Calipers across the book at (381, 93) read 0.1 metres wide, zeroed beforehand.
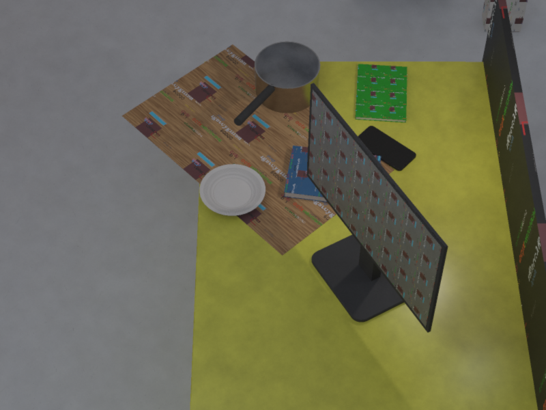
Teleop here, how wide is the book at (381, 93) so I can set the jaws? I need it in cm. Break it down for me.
Actual size = 10.0 cm (given)
Answer: 10.0 cm
